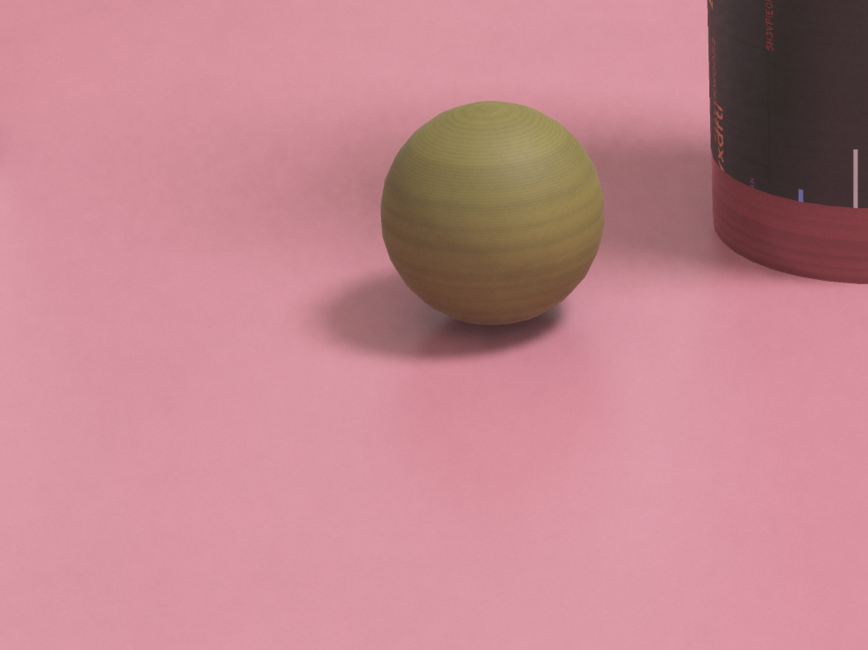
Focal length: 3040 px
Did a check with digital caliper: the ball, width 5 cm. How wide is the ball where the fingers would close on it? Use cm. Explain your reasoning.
Physical size ≈ 5.0 cm, as given
No estimate is needed, so the answer is 5.0 cm.
